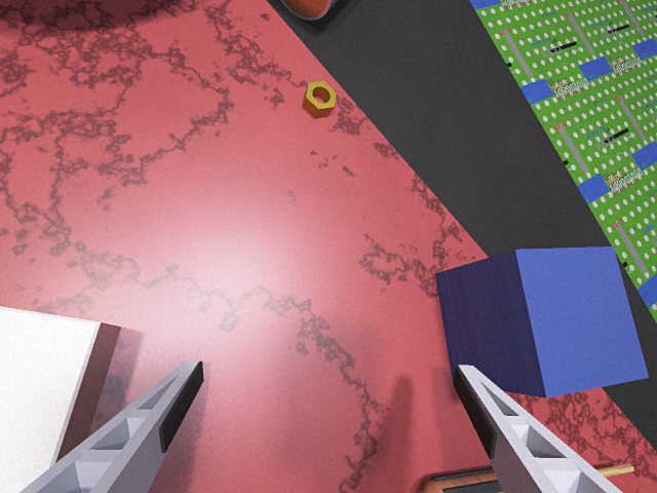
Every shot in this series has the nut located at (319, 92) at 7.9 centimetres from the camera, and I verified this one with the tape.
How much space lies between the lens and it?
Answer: 7.9 centimetres
